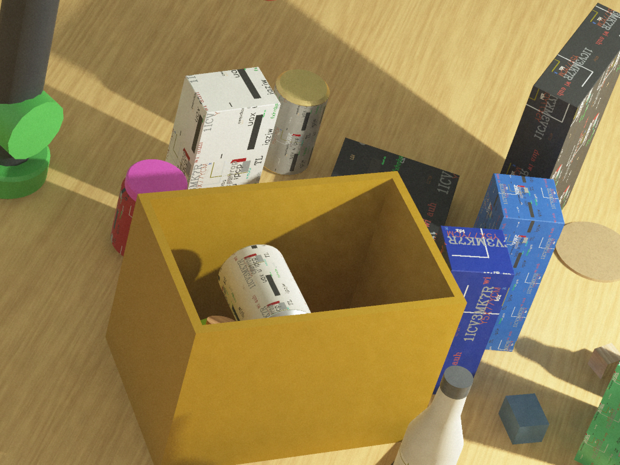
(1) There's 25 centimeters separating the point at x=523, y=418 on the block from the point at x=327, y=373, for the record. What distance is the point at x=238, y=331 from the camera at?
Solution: About 199 centimeters
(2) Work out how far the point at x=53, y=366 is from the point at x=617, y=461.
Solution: About 57 centimeters
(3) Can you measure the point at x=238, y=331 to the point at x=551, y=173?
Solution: About 45 centimeters
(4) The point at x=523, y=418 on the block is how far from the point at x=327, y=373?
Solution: 25 centimeters
